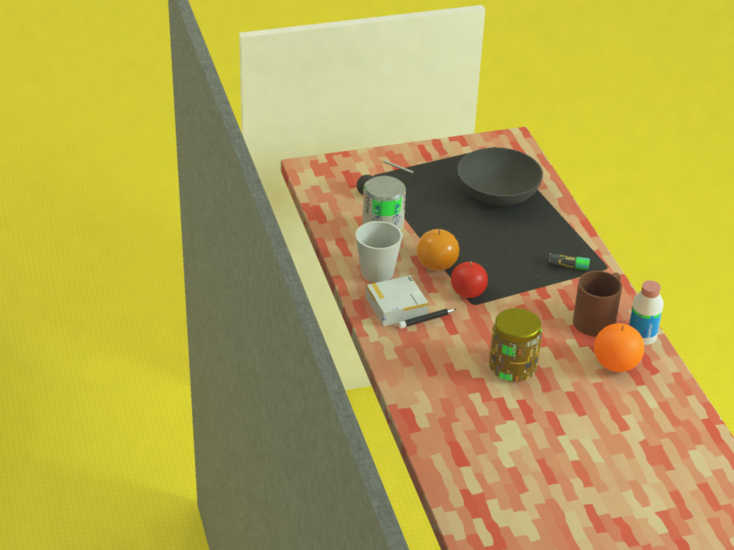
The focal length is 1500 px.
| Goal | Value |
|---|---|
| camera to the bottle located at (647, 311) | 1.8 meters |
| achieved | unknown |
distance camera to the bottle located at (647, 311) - 2.45 meters
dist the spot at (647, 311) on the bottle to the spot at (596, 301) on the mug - 0.08 meters
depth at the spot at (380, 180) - 2.65 meters
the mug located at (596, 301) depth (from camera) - 2.46 meters
